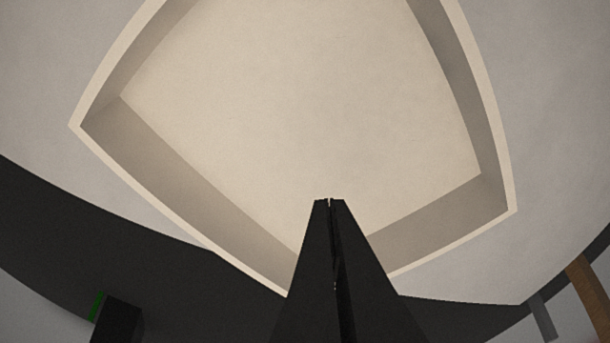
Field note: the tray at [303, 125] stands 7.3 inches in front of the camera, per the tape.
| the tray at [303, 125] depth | 7.3 inches |
